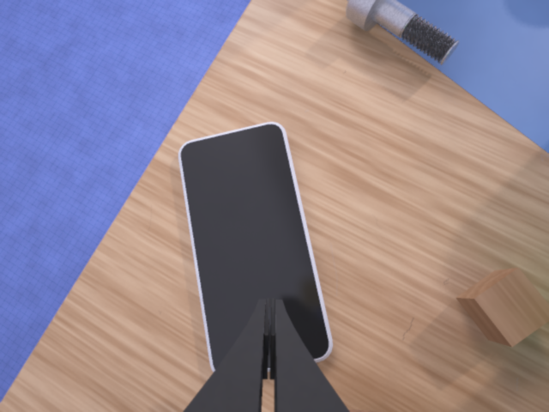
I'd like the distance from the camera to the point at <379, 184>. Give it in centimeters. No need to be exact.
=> I'd say 23 cm.
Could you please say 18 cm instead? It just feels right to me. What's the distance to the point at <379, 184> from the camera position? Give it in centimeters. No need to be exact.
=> The depth is 23 cm.
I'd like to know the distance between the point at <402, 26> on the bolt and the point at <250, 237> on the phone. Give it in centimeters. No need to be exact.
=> Looks like 15 cm.
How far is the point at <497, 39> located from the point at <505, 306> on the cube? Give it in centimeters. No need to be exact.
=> approx 16 cm
